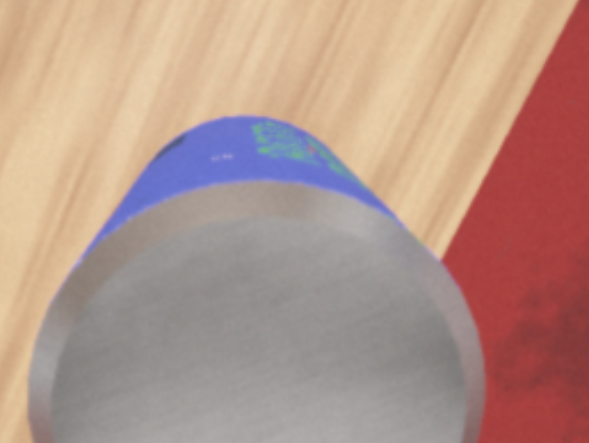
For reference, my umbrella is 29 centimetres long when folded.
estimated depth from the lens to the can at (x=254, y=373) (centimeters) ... 11.1
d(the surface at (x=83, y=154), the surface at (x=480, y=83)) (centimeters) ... 11
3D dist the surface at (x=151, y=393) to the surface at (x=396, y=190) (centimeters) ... 13.5
